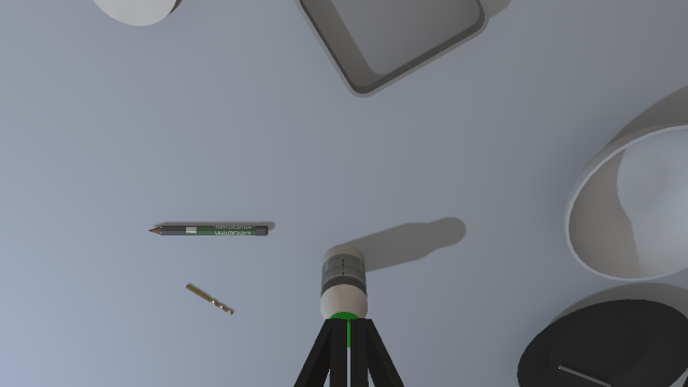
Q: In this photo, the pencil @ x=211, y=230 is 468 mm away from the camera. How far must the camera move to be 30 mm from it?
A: 438 mm
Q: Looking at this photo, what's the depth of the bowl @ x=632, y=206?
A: 463 mm
